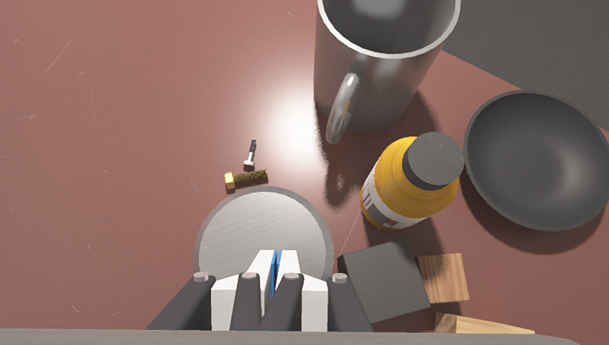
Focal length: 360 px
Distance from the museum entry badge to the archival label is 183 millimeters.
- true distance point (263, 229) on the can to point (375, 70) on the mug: 122 millimeters
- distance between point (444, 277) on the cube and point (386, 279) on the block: 45 millimeters
